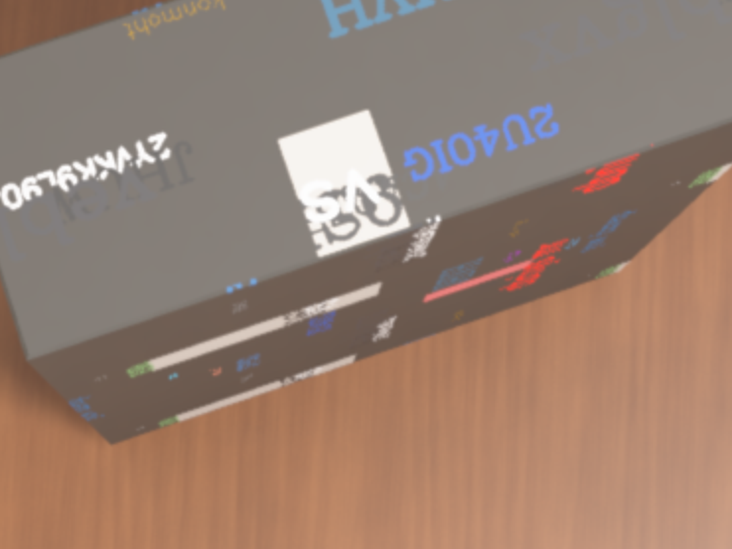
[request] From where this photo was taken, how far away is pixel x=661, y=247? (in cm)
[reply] 61.6
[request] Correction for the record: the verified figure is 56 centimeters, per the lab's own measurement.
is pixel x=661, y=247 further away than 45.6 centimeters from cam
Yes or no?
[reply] Yes
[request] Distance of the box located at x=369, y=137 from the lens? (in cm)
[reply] 36
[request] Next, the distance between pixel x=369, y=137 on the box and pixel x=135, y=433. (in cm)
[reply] 19.7
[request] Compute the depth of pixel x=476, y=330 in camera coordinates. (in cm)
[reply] 55.4
